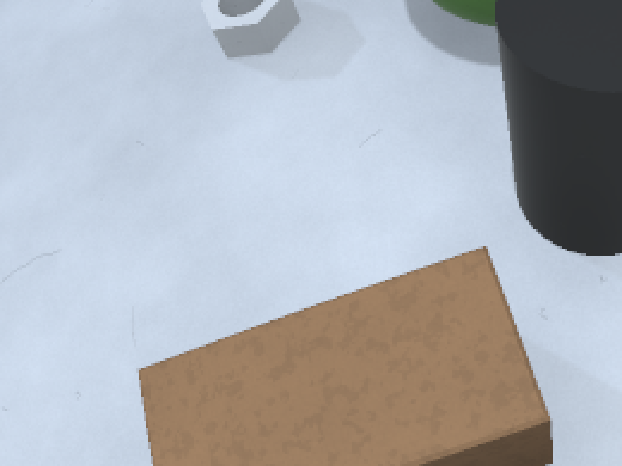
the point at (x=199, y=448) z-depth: 13 cm.
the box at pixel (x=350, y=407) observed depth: 12 cm.
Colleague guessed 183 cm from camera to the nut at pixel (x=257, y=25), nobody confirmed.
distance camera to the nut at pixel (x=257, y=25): 22 cm.
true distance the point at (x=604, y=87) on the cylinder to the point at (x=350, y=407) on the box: 7 cm.
